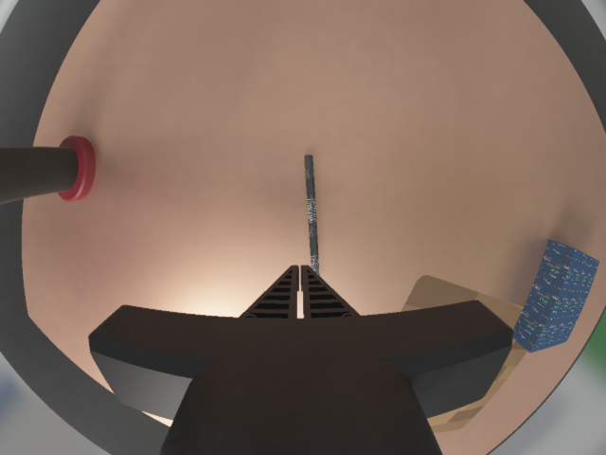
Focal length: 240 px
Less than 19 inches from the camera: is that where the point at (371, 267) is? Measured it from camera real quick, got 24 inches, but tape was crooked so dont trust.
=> yep
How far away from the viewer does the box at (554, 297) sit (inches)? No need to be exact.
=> roughly 9 inches
